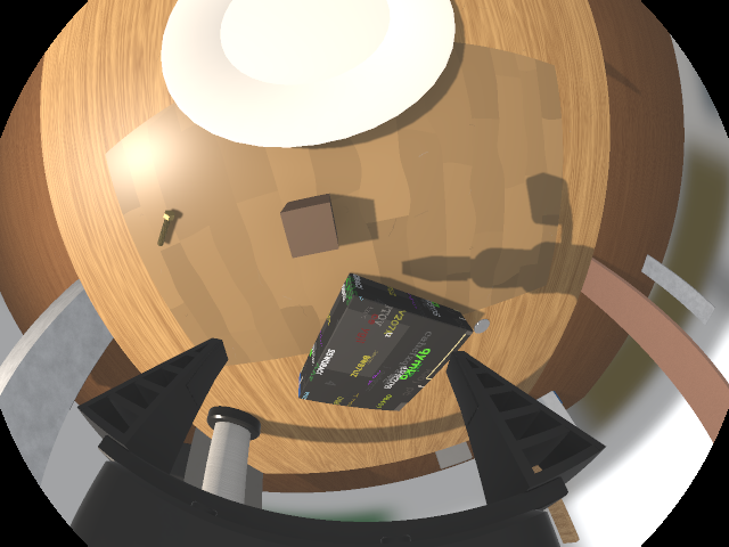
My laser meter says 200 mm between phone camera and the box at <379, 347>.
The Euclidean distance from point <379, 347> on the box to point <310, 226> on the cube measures 117 mm.
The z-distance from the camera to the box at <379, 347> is 200 mm.
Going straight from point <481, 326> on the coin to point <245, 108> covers 307 mm.
